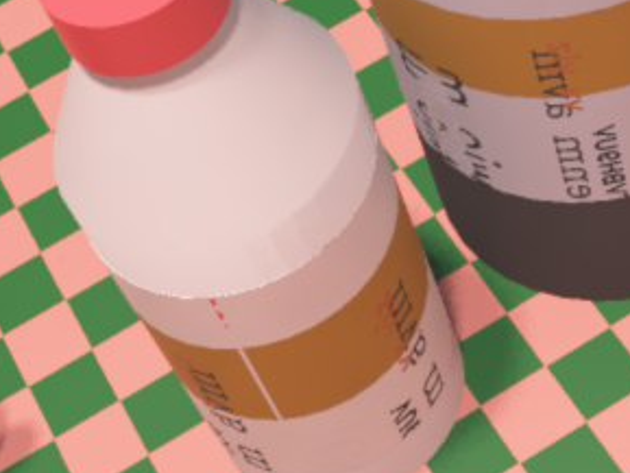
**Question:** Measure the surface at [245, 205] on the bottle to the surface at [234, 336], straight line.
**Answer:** 36 millimetres

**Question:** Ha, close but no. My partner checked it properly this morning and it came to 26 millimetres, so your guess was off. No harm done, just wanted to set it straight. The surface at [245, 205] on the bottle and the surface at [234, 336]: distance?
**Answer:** 26 millimetres

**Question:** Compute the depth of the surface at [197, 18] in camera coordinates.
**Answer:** 217 millimetres

